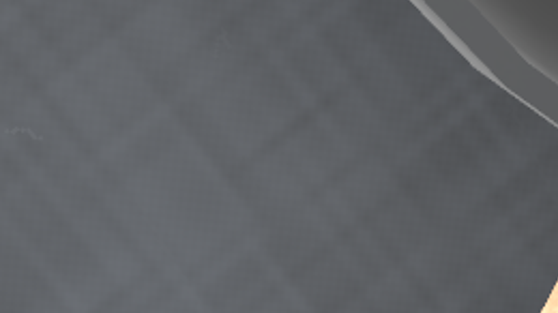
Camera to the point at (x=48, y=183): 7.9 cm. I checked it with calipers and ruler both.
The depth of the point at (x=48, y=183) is 7.9 cm.
